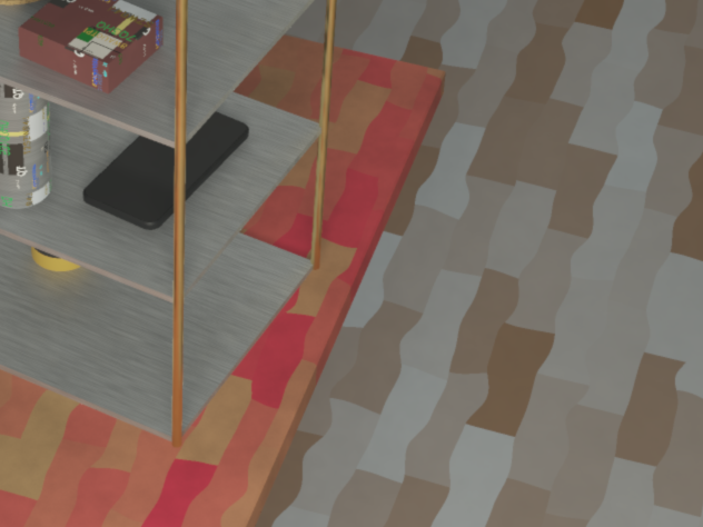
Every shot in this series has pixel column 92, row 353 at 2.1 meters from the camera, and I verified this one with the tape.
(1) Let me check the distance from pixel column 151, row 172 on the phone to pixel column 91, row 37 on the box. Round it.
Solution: about 0.2 meters
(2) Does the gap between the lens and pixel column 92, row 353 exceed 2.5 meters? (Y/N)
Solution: N
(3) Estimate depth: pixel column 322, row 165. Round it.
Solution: about 2.1 meters
